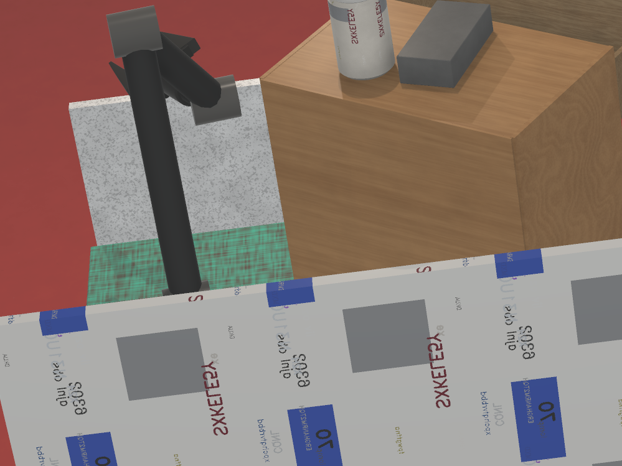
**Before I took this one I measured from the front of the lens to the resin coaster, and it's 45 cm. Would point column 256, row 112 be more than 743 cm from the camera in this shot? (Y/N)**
N

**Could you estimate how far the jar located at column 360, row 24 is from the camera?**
440 cm or so.

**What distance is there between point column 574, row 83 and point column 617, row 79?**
14 cm

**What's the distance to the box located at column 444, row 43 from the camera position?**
It's about 442 cm away.

